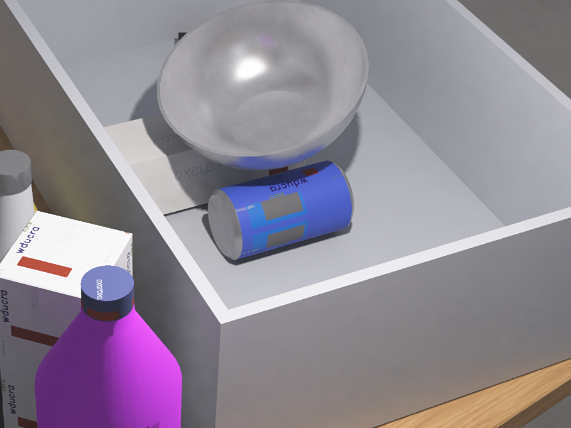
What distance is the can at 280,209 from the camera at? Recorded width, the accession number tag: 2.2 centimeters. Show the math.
Real size ≈ 6.4 cm
Edges: (272, 175), (290, 243)
Apparent size = √((290 − 272)² + (243 − 175)²) = 70 px
Focal length ≈ 1380 px
Depth = focal length × real size ÷ apparent size = 1380 × 6.4 ÷ 70 = 126.2 cm
